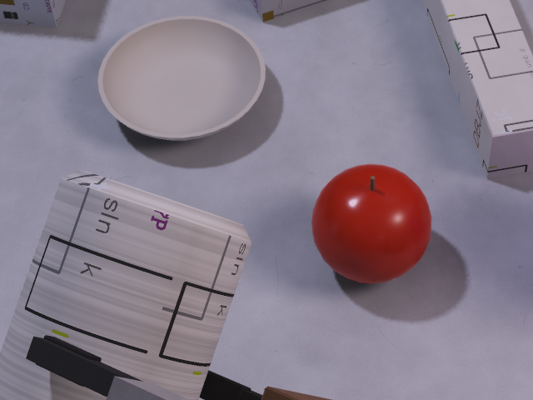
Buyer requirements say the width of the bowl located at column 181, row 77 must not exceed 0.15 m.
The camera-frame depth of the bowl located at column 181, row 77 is 0.896 m.
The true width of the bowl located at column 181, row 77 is 0.105 m.
